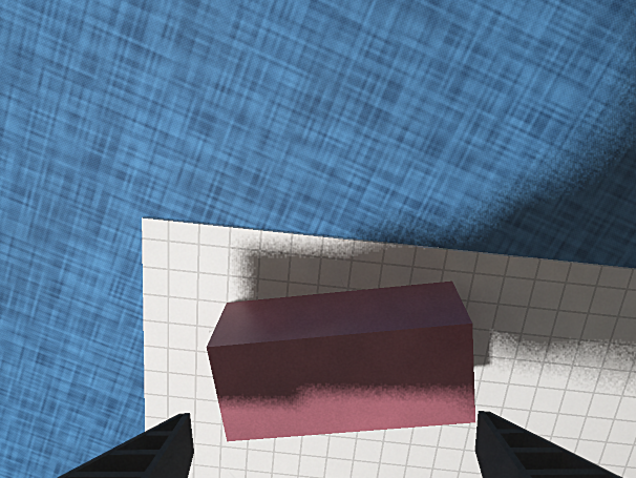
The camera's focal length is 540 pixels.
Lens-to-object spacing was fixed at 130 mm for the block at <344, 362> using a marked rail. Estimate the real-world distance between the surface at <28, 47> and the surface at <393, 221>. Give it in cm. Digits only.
10.1
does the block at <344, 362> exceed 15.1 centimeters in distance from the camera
No
